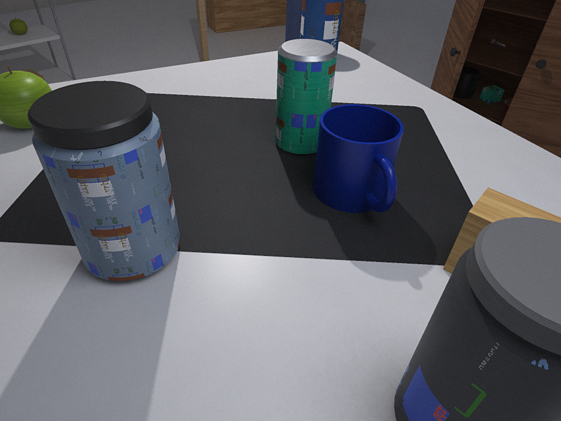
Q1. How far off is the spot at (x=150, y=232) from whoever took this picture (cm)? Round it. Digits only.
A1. 31

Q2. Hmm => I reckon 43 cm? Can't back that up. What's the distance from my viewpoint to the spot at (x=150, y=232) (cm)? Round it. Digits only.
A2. 31

